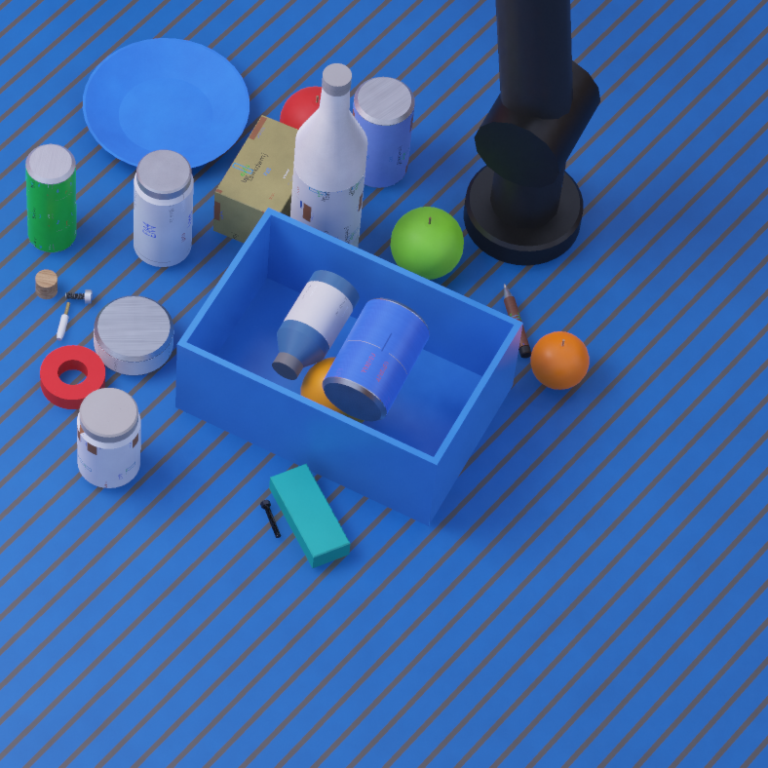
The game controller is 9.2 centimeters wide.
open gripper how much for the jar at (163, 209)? 6 centimeters.
